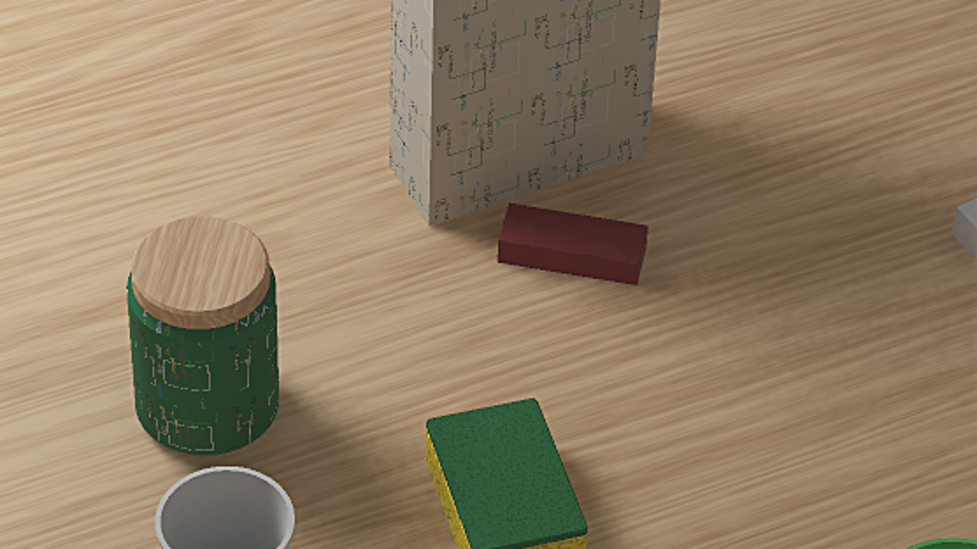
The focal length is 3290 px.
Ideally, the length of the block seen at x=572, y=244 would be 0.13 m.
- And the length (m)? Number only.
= 0.09
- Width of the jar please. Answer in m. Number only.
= 0.09
